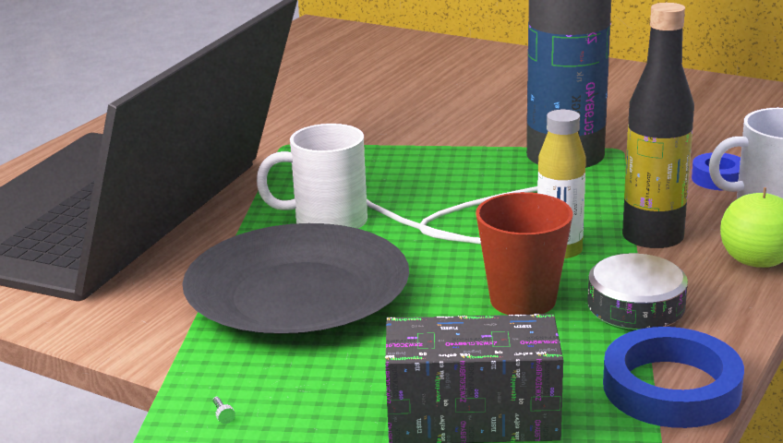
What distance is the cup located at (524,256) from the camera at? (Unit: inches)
41.7 inches or so.

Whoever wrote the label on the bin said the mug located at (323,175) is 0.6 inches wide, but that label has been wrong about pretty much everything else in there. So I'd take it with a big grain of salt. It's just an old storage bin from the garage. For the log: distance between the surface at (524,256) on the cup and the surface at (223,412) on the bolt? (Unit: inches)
That's roughly 11.3 inches.

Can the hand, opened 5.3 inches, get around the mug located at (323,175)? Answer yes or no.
yes

